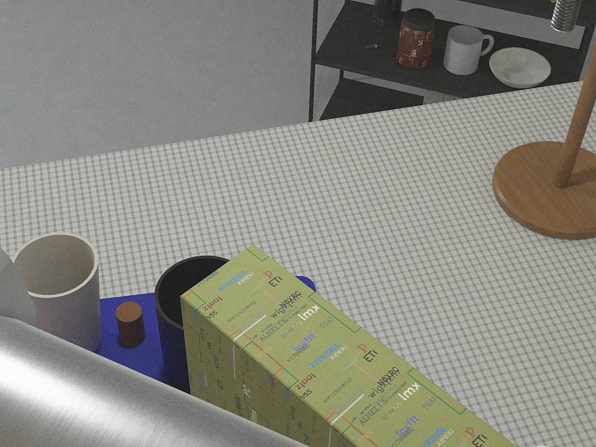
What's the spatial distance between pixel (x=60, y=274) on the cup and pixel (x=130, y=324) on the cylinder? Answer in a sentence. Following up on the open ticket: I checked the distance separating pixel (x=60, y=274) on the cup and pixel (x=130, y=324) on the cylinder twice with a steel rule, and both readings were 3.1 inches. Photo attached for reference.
The Euclidean distance from pixel (x=60, y=274) on the cup to pixel (x=130, y=324) on the cylinder measures 3.1 inches.

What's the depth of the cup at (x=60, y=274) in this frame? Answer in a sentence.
Seen from the camera, the cup at (x=60, y=274) lies at a depth of 33.3 inches.

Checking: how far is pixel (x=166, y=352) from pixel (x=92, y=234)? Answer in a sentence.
Measured point to point, pixel (x=166, y=352) and pixel (x=92, y=234) are 8.6 inches apart.

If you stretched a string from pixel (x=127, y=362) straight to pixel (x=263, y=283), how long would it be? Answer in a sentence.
The Euclidean distance from pixel (x=127, y=362) to pixel (x=263, y=283) measures 14 inches.

